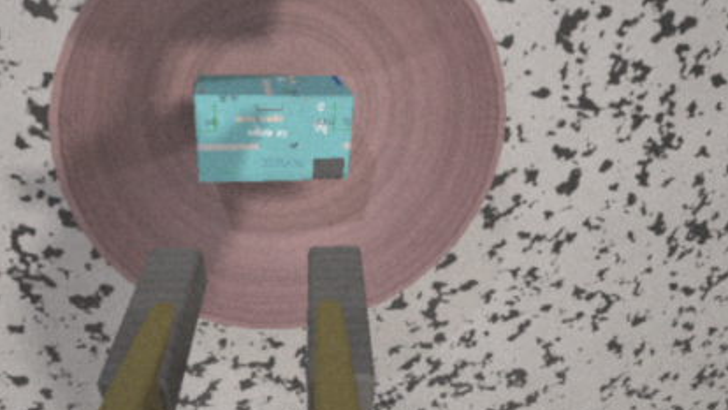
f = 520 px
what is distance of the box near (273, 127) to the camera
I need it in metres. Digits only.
0.208
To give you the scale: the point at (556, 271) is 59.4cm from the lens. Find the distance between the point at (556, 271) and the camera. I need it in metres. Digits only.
0.594
